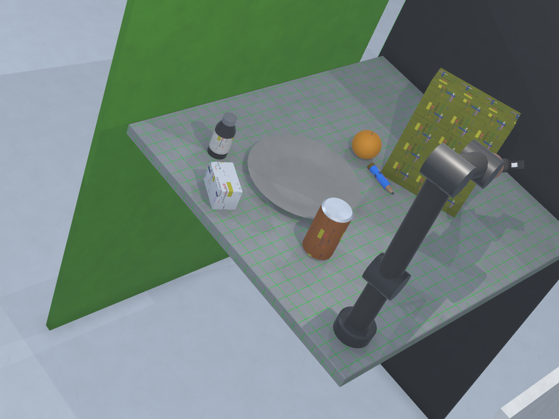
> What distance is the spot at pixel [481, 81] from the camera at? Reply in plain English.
About 2.28 m.
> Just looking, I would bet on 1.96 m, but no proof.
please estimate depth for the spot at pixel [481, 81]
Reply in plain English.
It's 2.28 m away.
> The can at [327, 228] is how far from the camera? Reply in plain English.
Its depth is about 1.81 m.
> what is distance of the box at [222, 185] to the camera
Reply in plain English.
Around 1.86 m.
